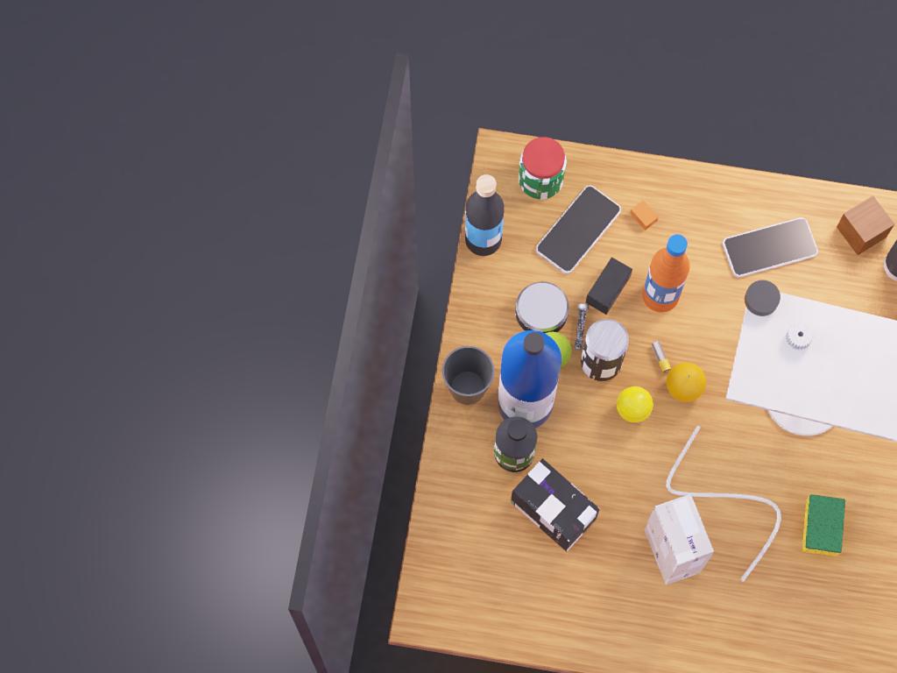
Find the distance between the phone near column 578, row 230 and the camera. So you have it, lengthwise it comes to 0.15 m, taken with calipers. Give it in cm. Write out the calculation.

True span = 15.0 cm (your figure)
Endpoints: (551, 262), (605, 196)
Apparent span = √((605 - 551)² + (262 - 196)²) = 85 px
Focal length ≈ 1880 px
Distance from the camera = focal length · true span / apparent span = 1880 · 15.0 / 85 = 331.8 cm
